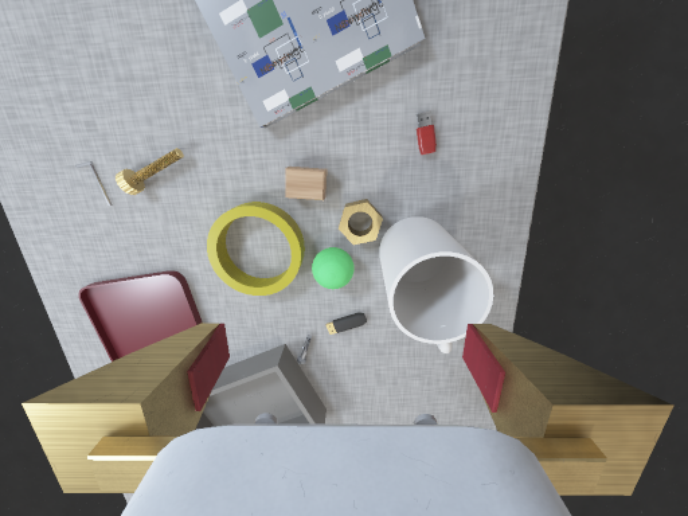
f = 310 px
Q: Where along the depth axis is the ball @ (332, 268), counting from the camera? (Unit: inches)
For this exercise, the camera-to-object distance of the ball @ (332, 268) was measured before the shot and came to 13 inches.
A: 13 inches.
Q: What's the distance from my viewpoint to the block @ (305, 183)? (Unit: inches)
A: Around 12.7 inches.
